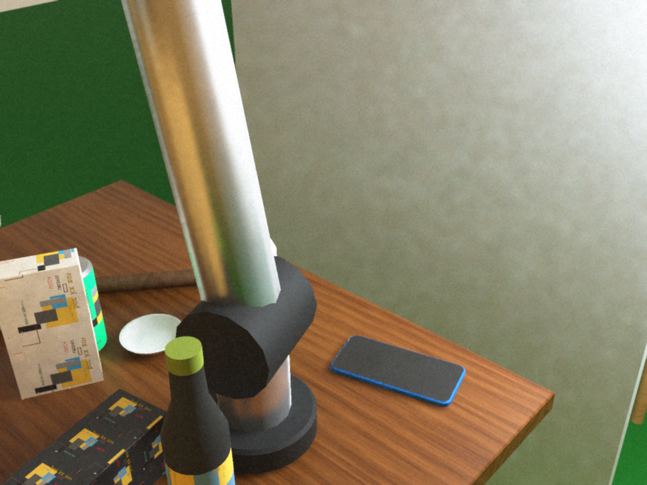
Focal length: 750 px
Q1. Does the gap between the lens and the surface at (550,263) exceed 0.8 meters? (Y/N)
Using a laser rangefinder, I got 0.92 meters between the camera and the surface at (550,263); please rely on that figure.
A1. Y.

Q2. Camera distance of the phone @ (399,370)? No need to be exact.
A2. 0.7 meters.

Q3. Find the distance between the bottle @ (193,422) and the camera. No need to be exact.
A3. 0.48 meters.

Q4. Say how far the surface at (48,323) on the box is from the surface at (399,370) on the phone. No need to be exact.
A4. 0.32 meters.

